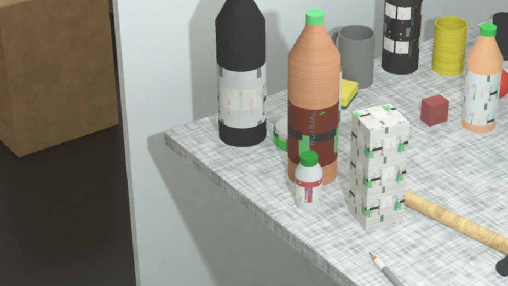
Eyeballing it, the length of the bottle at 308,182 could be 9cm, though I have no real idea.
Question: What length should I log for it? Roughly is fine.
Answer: 10cm or so.

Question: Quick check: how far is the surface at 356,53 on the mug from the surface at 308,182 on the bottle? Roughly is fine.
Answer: That's roughly 44cm.

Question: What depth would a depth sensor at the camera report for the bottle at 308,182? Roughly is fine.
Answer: Roughly 207cm from the viewpoint.

